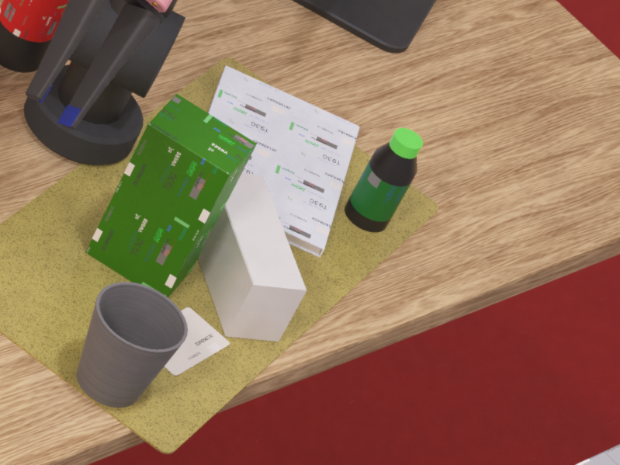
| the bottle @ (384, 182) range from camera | 323 centimetres. |
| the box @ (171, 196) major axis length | 17 centimetres. |
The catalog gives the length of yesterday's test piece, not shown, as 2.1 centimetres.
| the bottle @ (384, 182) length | 11 centimetres. |
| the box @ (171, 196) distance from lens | 300 centimetres. |
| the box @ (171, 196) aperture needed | 9 centimetres. |
